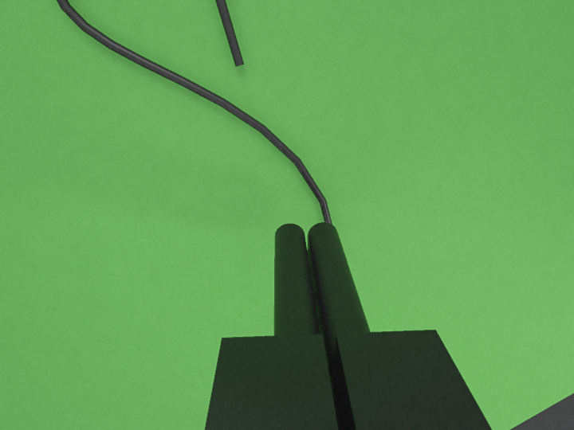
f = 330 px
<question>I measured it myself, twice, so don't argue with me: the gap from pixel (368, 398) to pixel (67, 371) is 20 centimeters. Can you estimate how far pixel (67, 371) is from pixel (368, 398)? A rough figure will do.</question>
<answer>20 centimeters.</answer>
